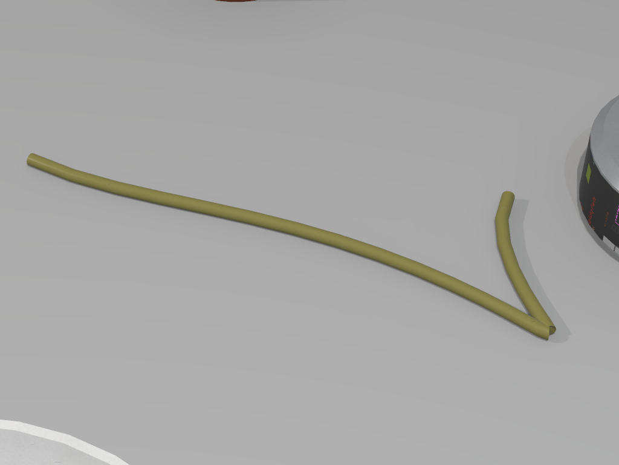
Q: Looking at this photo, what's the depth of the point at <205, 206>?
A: around 492 millimeters
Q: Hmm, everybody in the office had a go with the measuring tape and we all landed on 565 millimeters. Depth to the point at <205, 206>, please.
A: 565 millimeters
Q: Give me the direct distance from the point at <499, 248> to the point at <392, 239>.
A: around 45 millimeters
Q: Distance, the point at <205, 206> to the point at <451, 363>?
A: around 129 millimeters
